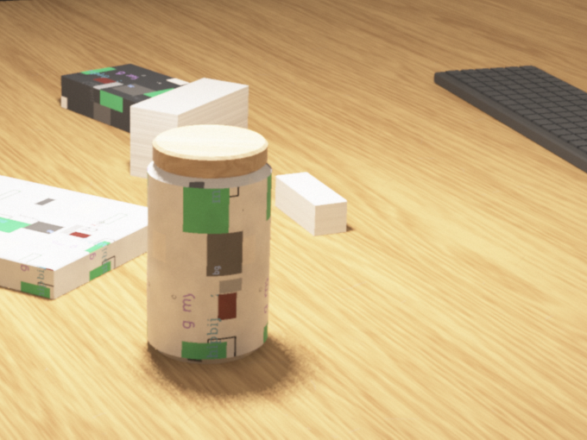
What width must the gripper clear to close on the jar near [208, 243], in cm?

8 centimeters

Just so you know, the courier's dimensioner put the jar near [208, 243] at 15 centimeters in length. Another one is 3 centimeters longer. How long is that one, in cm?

18 centimeters

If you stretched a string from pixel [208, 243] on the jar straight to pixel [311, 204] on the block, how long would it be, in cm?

26.2 centimeters

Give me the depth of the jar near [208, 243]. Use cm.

96.4 centimeters

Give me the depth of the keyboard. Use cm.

152.8 centimeters

